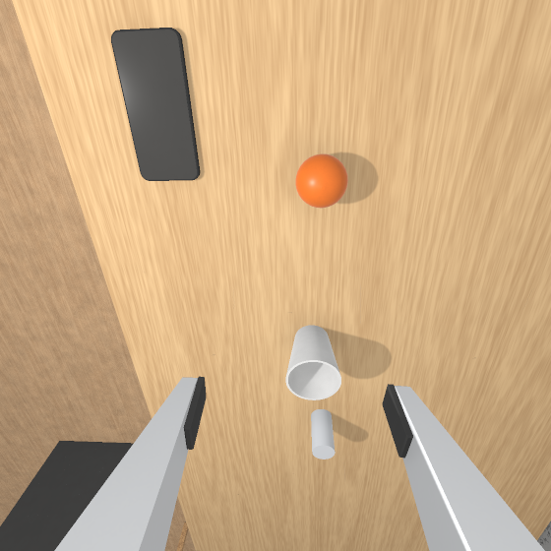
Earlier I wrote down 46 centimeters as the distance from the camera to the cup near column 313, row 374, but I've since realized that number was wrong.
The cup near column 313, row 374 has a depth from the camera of 47 centimeters.
